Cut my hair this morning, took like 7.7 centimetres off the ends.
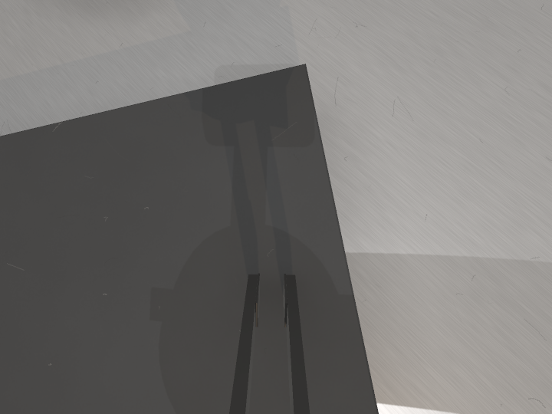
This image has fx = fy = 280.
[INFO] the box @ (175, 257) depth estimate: 12.1 centimetres
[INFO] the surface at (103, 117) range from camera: 13.7 centimetres
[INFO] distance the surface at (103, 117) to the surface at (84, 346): 10.6 centimetres
